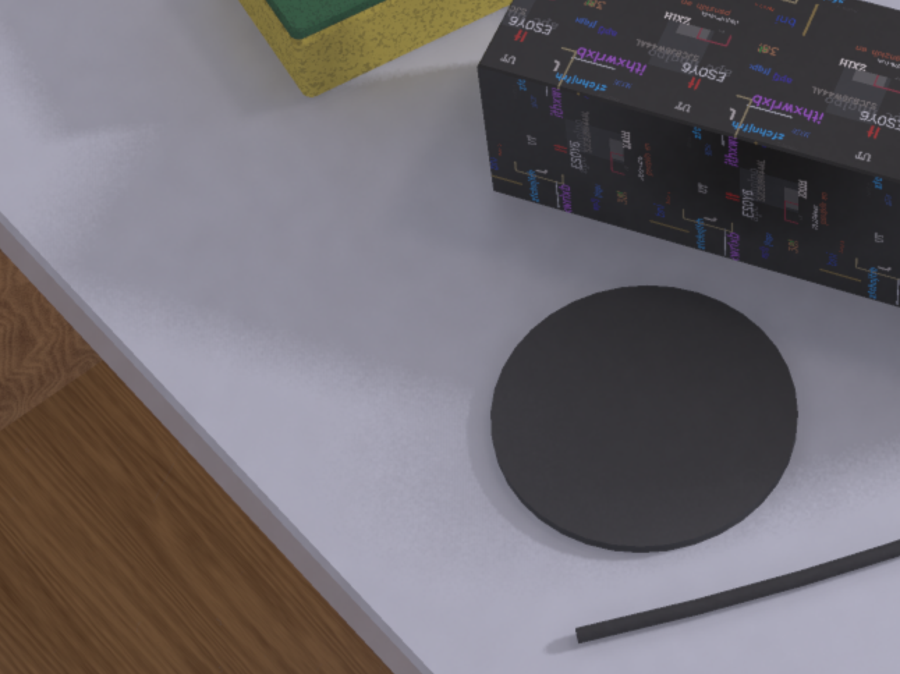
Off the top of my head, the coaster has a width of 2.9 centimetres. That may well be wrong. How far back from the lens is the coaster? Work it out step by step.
Actual size ≈ 9.6 cm
Edge pixels: (491, 419), (797, 419)
Apparent size = 797 - 491 = 306 px
Focal length ≈ 2740 px
Distance from the camera = focal length · actual size / apparent size = 2740 · 9.6 / 306 = 86.0 cm
